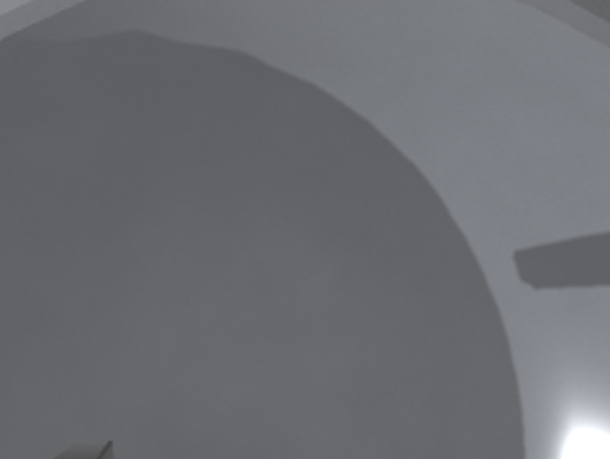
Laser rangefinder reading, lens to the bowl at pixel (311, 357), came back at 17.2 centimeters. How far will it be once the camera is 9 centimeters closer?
8.2 centimeters
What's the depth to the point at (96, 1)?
10.3 centimeters
